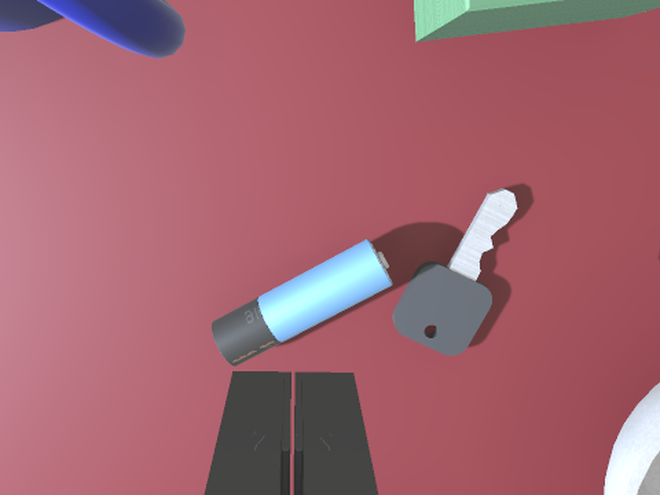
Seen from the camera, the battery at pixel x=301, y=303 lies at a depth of 15.9 centimeters.
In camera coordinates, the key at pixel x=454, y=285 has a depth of 17 centimeters.
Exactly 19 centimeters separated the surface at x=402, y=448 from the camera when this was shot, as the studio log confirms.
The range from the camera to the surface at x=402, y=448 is 19 centimeters.
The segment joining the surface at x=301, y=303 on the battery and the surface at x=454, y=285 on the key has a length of 4.5 centimeters.
